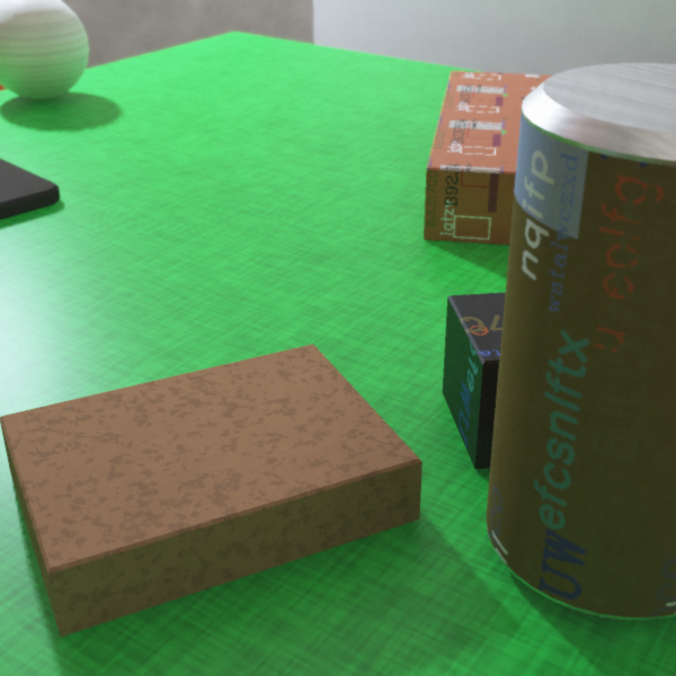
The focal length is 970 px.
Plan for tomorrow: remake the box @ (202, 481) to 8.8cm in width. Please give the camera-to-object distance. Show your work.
Real size ≈ 9.8 cm
Edges: (27, 527), (382, 419)
Apparent size = sqrt((382 - 27)^2 + (527 - 419)^2) = 371 px
Distance from the camera = focal length * real size / apparent size = 970 * 9.8 / 371 = 25.6 cm
